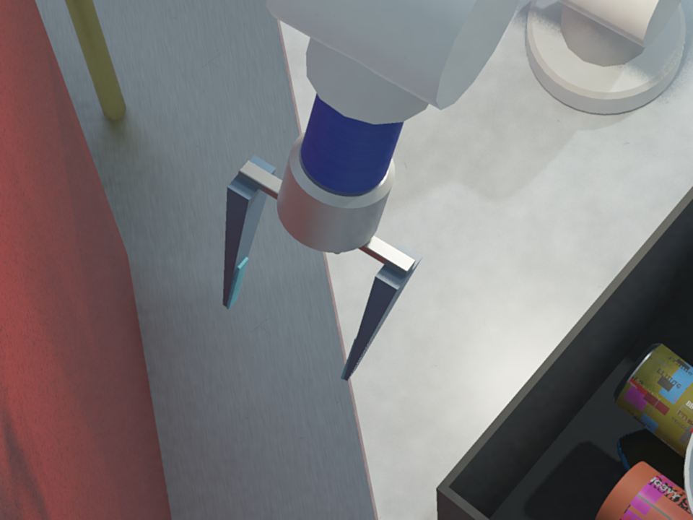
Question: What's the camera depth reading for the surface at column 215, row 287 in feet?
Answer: 9 feet

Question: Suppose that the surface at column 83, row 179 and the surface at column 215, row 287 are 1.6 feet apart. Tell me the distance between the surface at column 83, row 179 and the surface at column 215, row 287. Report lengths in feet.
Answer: 1.6 feet

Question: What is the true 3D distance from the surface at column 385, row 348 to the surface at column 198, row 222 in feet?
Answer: 3.5 feet

